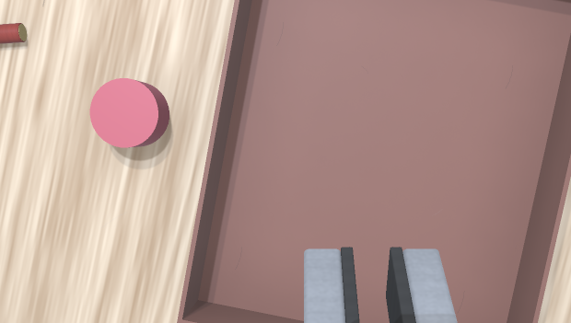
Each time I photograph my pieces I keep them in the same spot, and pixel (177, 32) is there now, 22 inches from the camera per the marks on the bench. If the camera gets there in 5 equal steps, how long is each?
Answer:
That comes to 4.4 inches.
